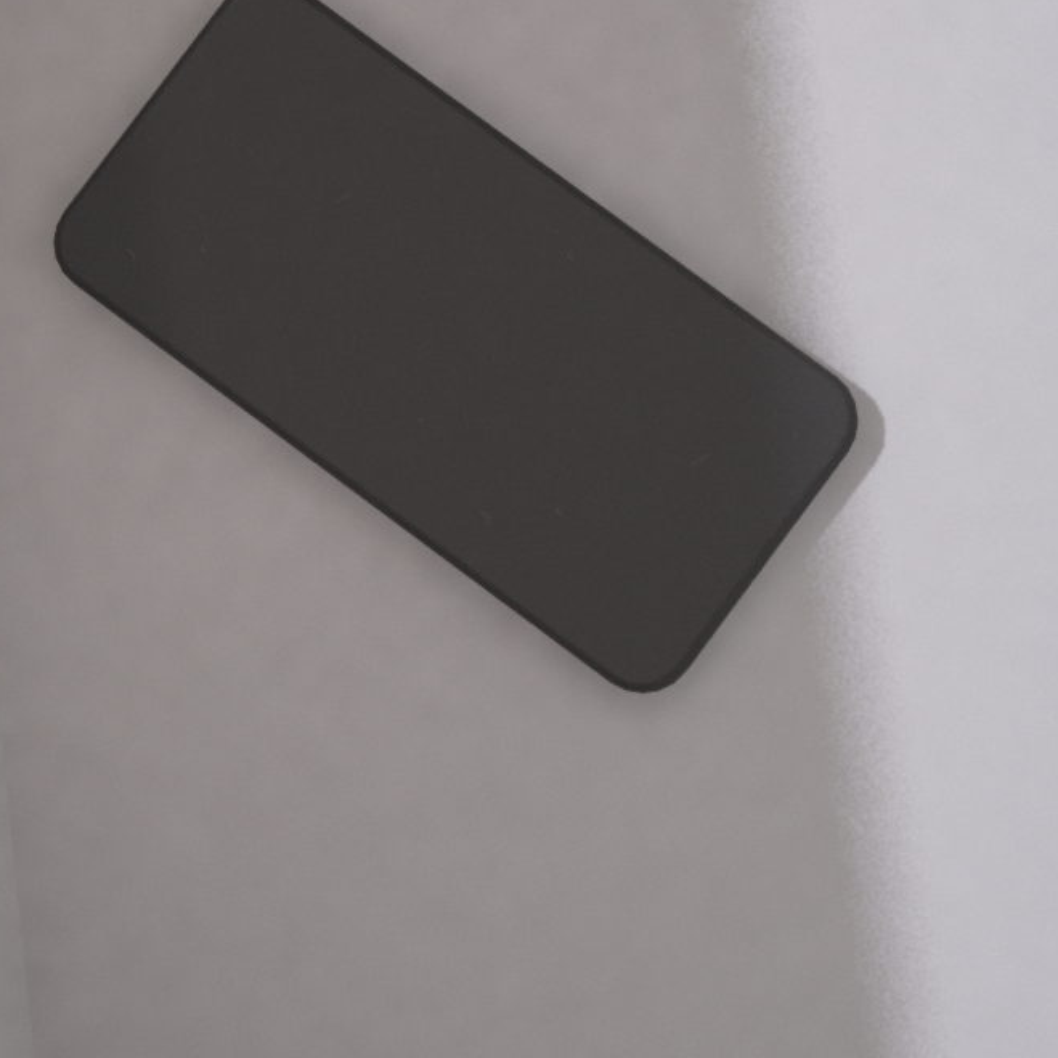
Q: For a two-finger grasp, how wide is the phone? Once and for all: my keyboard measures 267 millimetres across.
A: About 76 millimetres
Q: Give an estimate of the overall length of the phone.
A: About 157 millimetres
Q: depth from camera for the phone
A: About 628 millimetres
